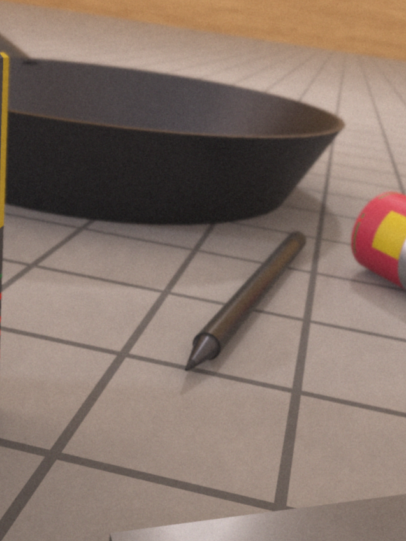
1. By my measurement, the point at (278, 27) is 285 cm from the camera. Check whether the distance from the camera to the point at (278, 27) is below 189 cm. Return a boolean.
false
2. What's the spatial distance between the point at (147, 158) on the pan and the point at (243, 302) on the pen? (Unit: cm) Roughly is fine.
9 cm
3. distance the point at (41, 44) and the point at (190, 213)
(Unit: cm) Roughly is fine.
92 cm
